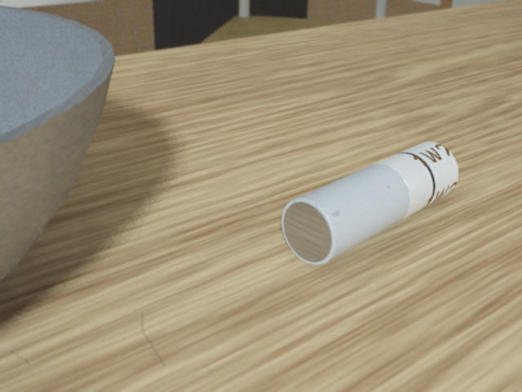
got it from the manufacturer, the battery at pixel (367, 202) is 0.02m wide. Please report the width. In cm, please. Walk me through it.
Physical span: about 2.0 cm (as stated)
No estimate is needed, so the answer is 2.0 cm.
